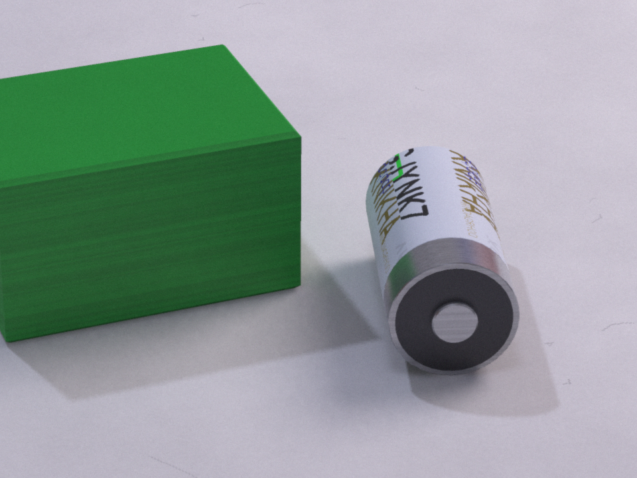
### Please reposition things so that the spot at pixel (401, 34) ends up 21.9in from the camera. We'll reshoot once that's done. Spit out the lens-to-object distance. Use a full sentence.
The distance between the lens and the spot at pixel (401, 34) is 24.7in.

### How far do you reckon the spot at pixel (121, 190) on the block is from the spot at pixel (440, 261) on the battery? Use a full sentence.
The distance from the spot at pixel (121, 190) on the block to the spot at pixel (440, 261) on the battery is 2.6in.

